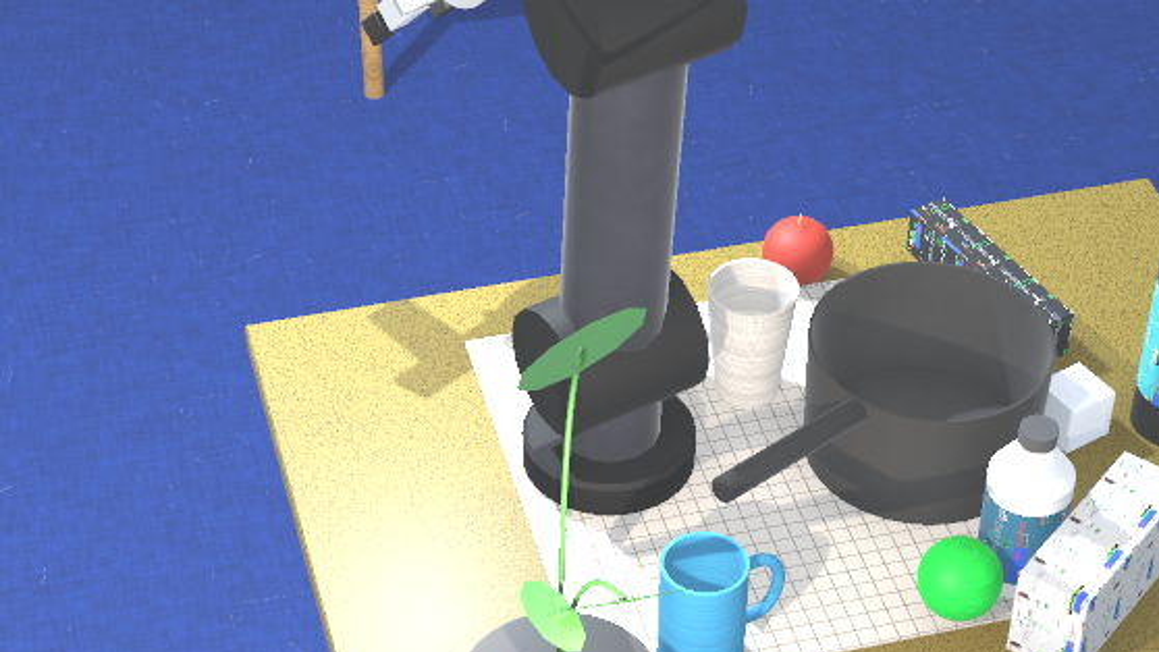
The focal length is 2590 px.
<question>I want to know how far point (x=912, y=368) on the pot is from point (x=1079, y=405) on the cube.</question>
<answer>approx. 0.5 feet</answer>
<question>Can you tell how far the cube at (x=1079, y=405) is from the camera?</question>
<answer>approx. 7 feet</answer>
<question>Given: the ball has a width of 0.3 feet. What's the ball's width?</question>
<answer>0.3 feet</answer>
